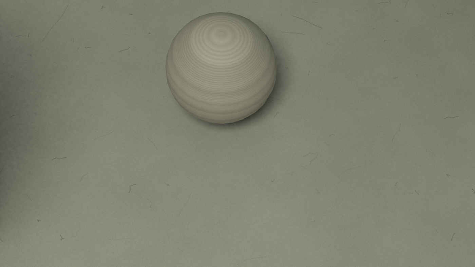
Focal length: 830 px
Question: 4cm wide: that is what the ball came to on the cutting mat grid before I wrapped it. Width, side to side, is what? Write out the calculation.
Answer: Physical span = 4.0 cm (your figure)
Answer: 4.0 cm
